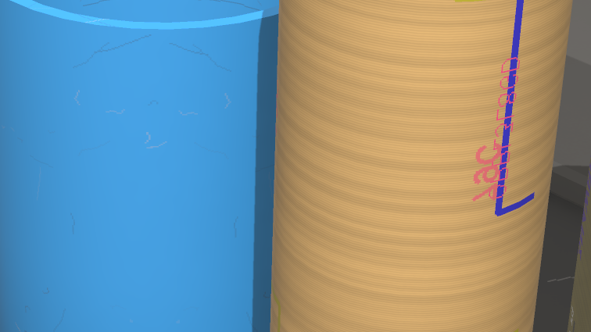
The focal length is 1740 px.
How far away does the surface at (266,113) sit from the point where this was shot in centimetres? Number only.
35.4
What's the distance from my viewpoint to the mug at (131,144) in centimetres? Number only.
35
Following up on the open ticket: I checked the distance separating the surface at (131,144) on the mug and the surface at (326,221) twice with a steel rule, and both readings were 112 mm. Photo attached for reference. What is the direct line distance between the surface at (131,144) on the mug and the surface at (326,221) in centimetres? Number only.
11.2
